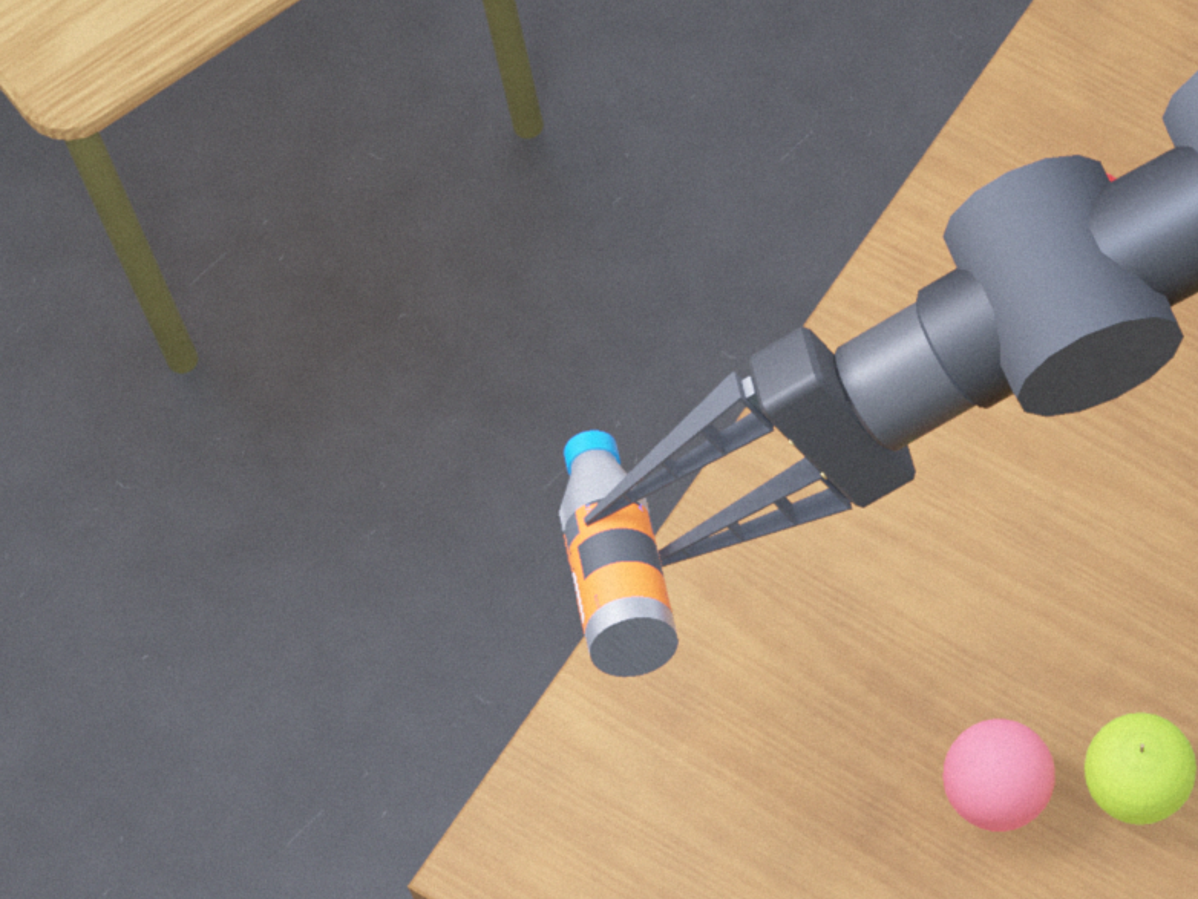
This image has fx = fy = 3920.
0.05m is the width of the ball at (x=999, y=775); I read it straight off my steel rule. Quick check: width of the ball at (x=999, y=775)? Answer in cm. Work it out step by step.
Physical span ≈ 5.0 cm (from the question)
No estimate is needed, so the answer is 5.0 cm.
